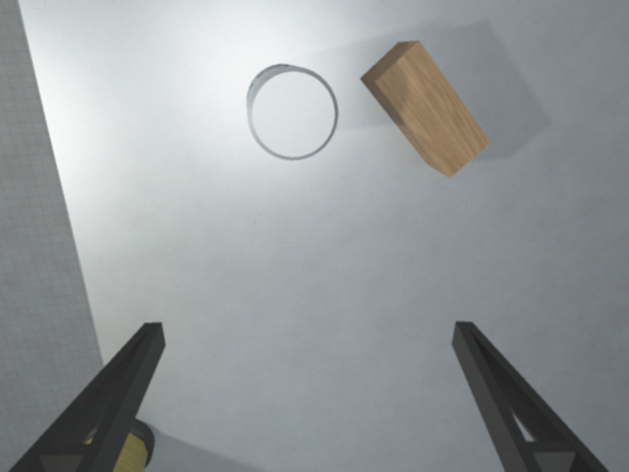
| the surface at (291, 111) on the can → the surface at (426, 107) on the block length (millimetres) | 142 |
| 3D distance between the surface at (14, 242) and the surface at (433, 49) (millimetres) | 1212 |
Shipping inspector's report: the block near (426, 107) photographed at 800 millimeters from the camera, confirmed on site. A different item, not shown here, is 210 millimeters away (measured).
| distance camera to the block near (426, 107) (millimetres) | 800 |
